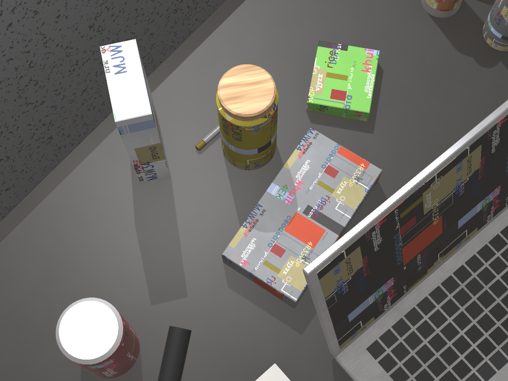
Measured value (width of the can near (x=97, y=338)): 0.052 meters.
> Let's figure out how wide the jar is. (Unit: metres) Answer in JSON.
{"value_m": 0.052}
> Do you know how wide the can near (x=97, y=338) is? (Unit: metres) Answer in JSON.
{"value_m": 0.052}
